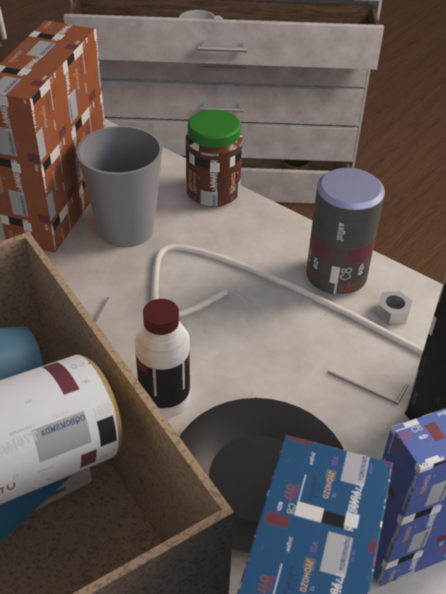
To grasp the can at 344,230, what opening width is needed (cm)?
6.4 cm
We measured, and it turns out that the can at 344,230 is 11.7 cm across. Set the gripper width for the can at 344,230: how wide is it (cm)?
11.7 cm
